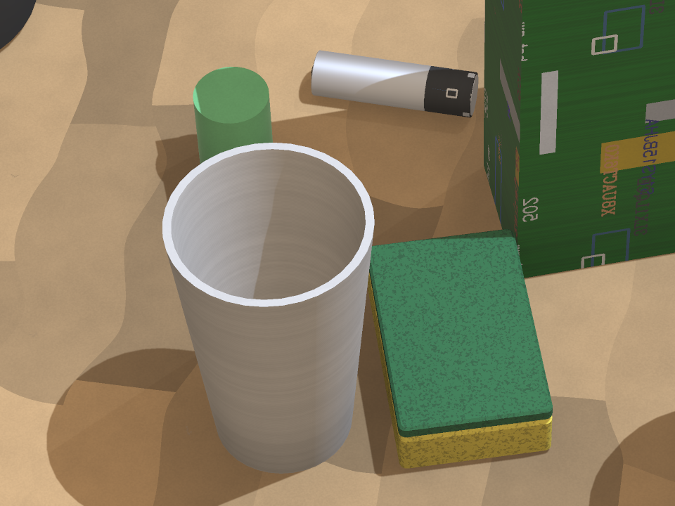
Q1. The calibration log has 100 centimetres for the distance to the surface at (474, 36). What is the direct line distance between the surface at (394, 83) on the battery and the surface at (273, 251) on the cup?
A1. Straight line: 11.3 centimetres.

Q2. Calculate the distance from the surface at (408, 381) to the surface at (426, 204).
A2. I get 8.9 centimetres.

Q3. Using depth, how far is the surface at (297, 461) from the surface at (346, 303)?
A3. Straight line: 7.5 centimetres.

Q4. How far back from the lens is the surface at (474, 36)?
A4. The depth is 100 centimetres.

